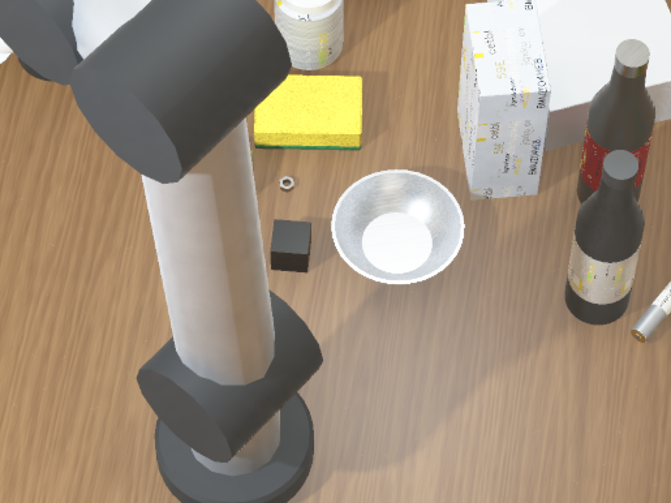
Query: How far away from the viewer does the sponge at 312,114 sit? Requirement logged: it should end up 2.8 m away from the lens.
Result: Around 2.53 m
